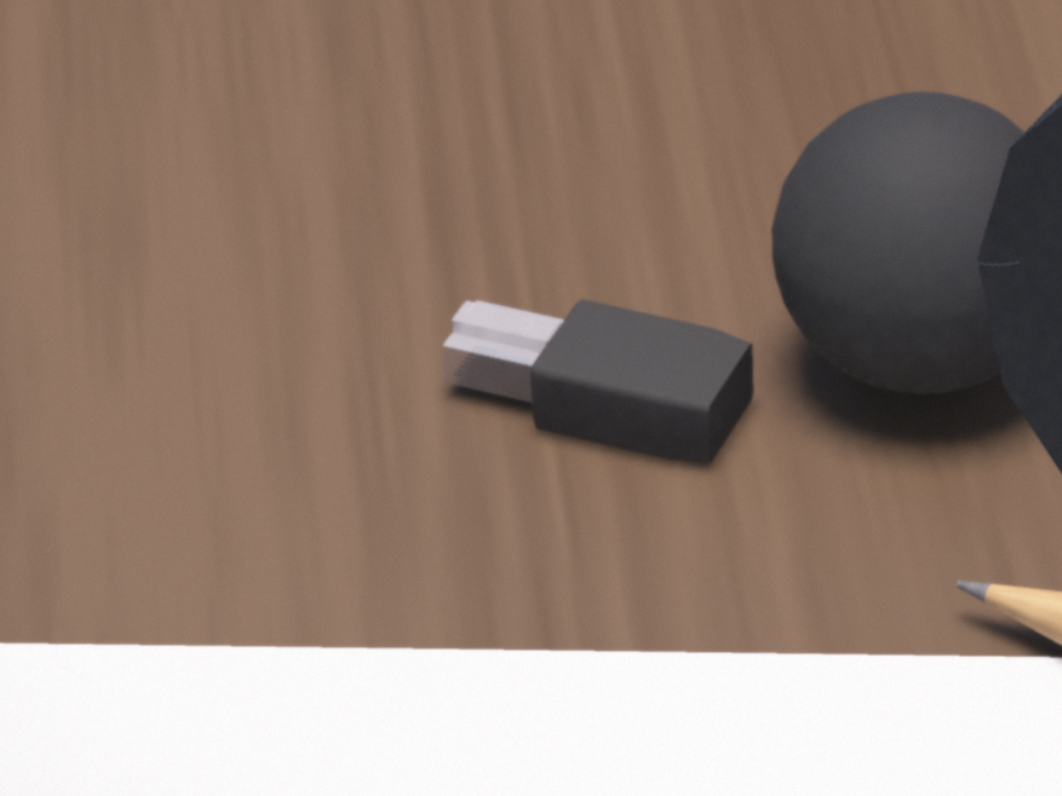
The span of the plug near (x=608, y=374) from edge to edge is 20 millimetres.
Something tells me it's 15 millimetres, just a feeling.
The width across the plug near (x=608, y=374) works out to 20 millimetres.
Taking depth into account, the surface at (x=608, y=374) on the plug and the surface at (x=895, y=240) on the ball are 46 millimetres apart.
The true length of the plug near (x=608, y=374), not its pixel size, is 44 millimetres.
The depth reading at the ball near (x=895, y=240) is 669 millimetres.
